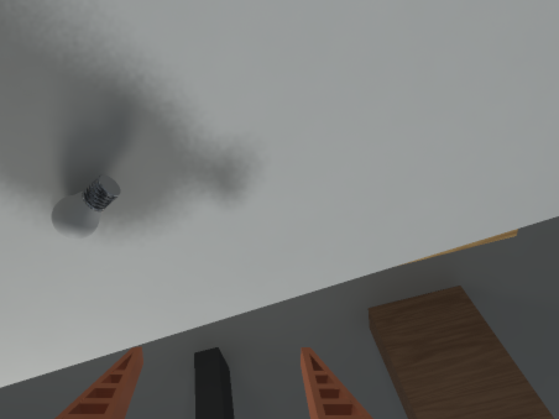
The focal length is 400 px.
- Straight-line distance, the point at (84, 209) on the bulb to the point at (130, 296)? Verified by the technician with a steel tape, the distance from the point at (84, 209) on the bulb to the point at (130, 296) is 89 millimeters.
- 89 millimeters.
